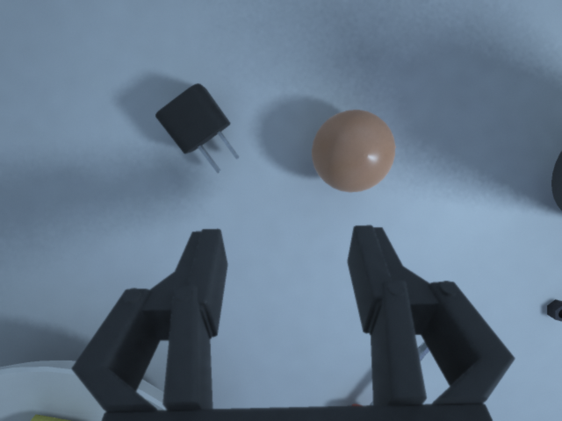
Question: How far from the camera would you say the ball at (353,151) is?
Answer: approx. 5.7 in

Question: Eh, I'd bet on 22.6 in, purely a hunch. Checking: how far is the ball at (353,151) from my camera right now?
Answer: approx. 5.7 in

